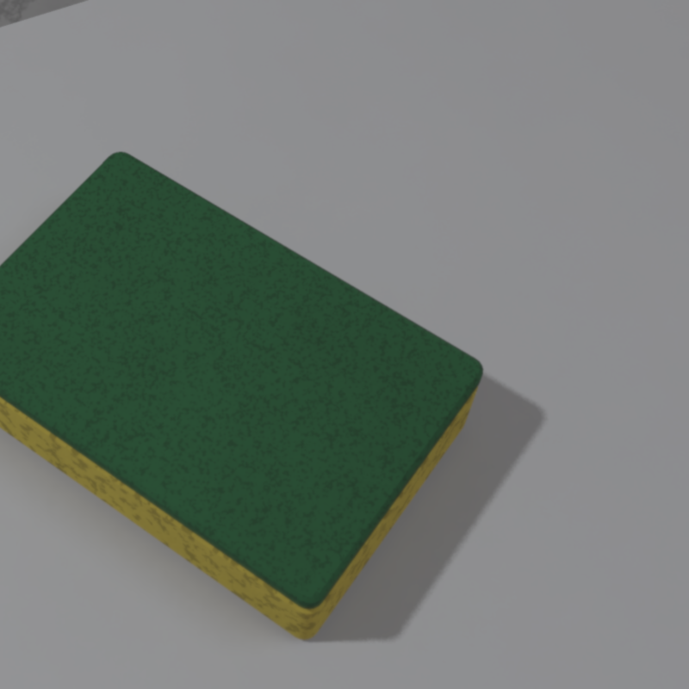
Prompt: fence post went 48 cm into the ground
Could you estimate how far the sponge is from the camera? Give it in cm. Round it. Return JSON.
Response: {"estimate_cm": 28}

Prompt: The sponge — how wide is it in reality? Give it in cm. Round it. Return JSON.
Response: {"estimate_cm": 8}

